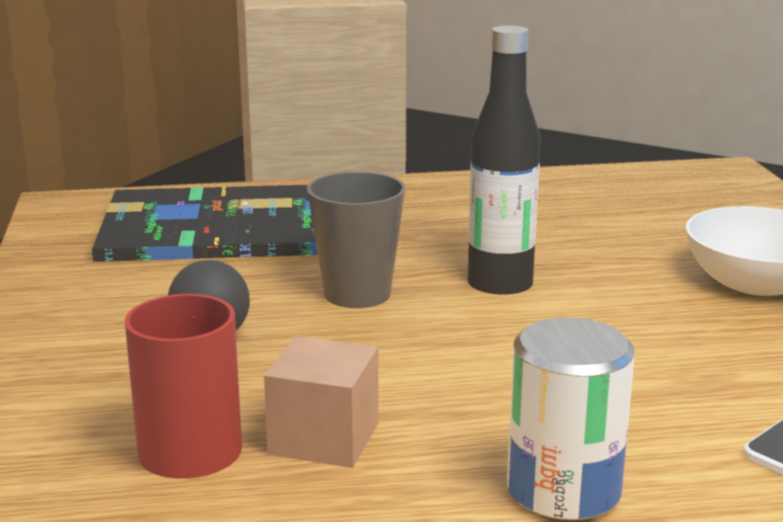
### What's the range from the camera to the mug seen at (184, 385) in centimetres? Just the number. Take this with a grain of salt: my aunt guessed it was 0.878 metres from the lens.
76

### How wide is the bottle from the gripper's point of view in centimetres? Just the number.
5.9

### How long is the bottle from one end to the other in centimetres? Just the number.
23.5

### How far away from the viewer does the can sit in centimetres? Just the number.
71

